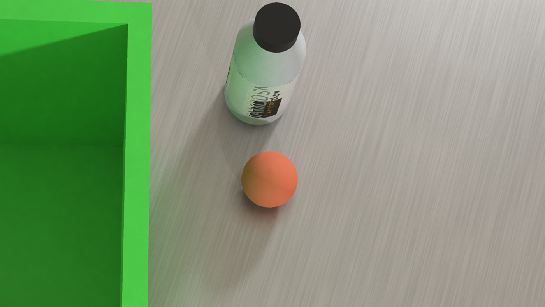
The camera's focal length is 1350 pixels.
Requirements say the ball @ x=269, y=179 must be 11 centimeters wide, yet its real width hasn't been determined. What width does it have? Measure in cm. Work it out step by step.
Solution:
Depth: about 94.4 cm
Edge pixels: (244, 191), (294, 166)
Size in the image = sqrt((294 - 244)^2 + (191 - 166)^2) = 56 px
Physical size = depth * size in the image / focal length = 94.4 * 56 / 1350 = 3.9 cm
